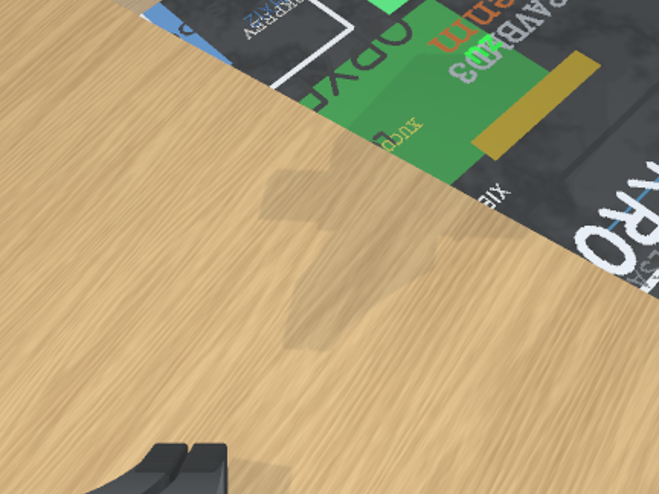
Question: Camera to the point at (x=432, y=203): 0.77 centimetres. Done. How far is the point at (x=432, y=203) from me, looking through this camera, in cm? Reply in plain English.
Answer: I think there's been a mix-up: it looks like 18.6 centimetres, not 0.77 centimetres.

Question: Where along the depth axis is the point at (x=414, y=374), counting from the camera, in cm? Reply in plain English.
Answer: Depth: 15.6 centimetres.

